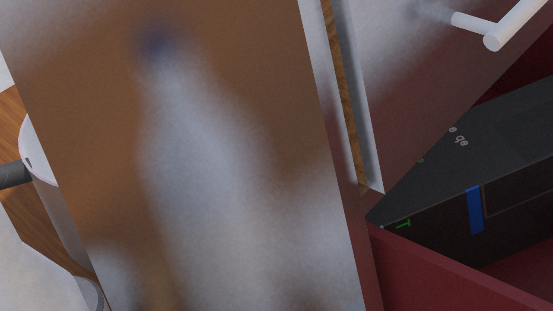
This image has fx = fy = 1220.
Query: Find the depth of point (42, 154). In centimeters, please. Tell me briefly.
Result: 116.6 centimetres or so.
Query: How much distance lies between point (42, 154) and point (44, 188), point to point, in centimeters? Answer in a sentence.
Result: They're about 9.6 centimetres apart.
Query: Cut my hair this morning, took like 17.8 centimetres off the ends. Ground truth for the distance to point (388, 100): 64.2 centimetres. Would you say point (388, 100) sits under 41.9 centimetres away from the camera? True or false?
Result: false
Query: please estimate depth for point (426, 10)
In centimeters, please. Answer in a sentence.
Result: The camera is 64.2 centimetres from point (426, 10).
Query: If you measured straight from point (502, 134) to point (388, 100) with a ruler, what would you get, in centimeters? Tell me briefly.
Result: 18.4 centimetres
